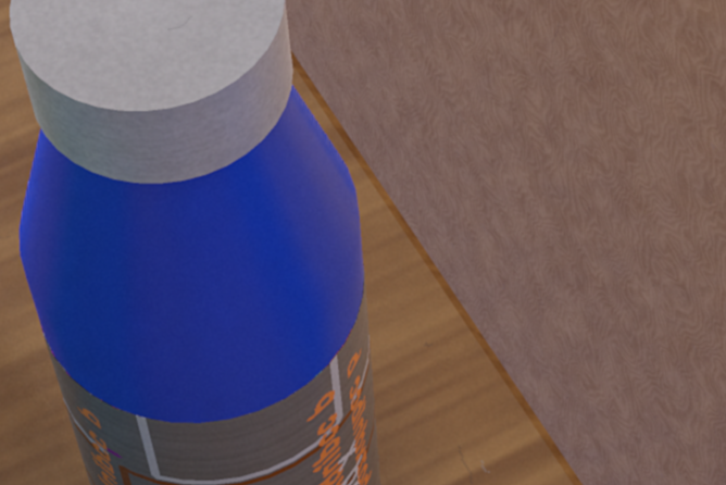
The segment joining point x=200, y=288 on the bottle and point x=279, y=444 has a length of 3.6 centimetres.
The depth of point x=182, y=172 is 24.2 centimetres.
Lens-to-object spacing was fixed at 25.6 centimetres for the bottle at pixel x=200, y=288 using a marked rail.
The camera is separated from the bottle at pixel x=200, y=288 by 25.6 centimetres.
